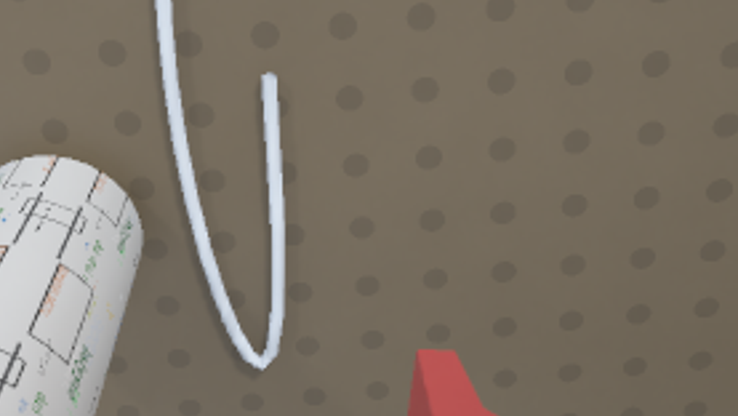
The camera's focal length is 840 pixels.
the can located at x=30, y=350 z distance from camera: 171 millimeters
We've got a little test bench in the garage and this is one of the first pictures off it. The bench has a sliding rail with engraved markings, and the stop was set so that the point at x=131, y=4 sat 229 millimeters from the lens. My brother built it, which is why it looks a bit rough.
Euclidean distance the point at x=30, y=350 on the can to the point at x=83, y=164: 83 millimeters
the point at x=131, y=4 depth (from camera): 229 millimeters
